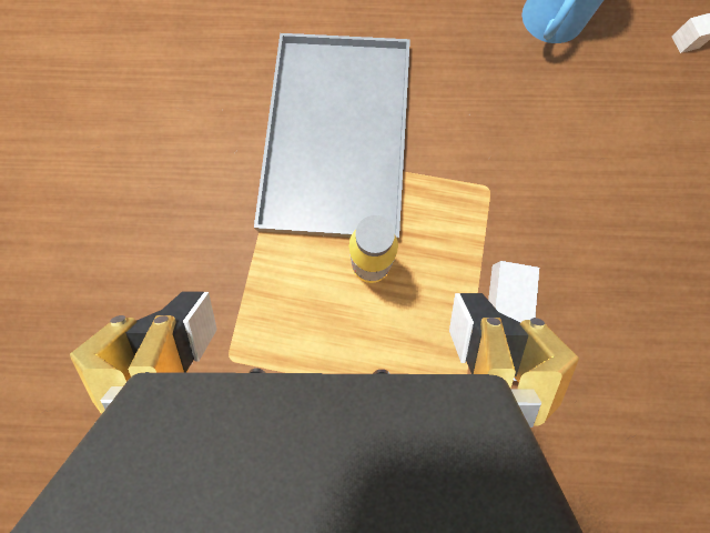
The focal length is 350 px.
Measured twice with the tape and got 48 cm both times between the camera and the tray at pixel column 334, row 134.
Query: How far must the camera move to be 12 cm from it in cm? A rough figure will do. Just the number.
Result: 36
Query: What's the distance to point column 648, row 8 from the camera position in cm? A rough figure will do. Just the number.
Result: 51
